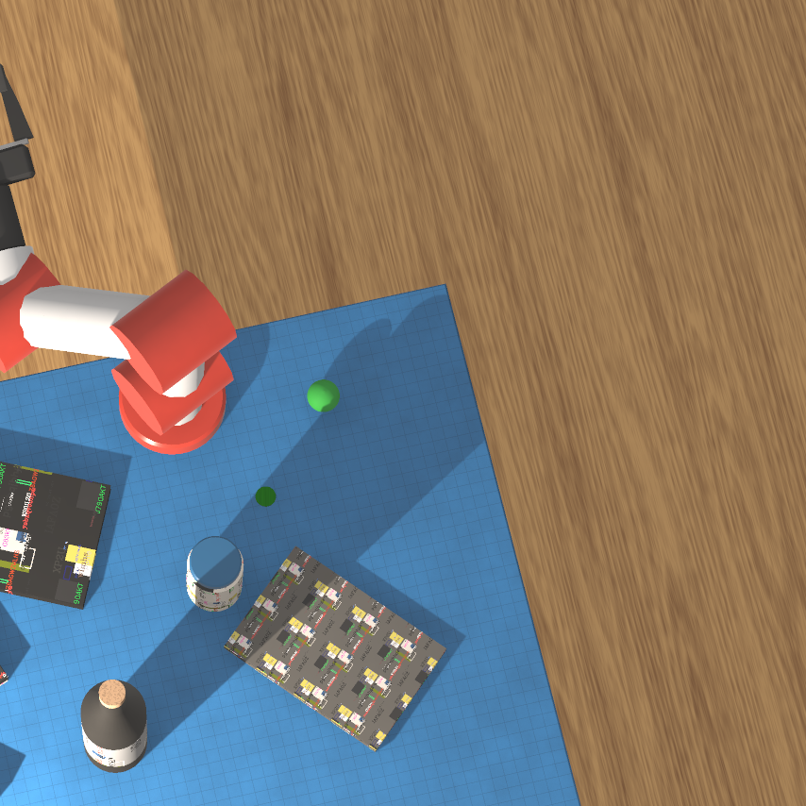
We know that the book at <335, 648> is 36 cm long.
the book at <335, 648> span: 36 cm.
